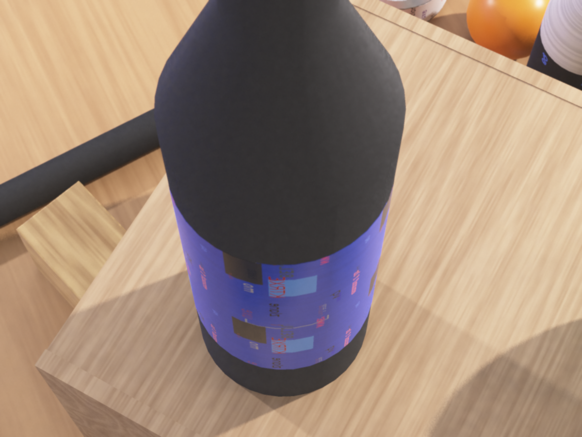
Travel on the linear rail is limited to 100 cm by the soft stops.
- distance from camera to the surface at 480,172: 53.3 cm
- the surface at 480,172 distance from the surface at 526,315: 7.5 cm
